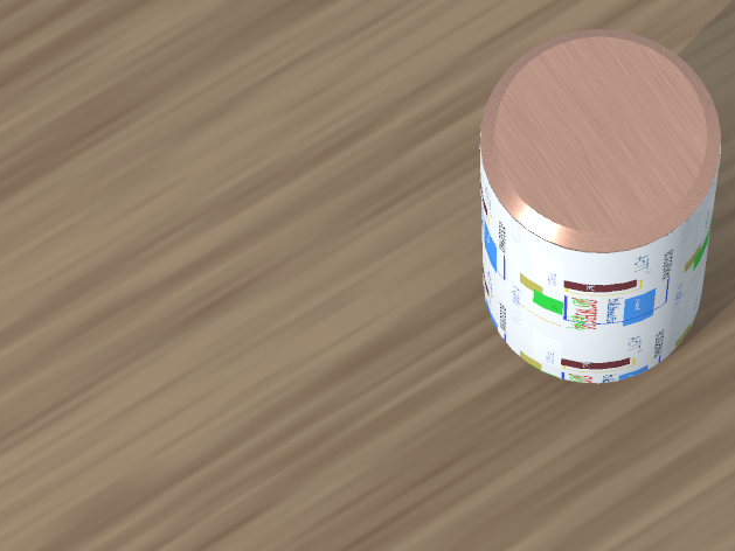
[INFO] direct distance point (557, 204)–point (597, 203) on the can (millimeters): 11
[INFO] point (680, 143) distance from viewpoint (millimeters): 1021
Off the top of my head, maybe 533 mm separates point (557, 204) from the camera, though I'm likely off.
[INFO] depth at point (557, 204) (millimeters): 1016
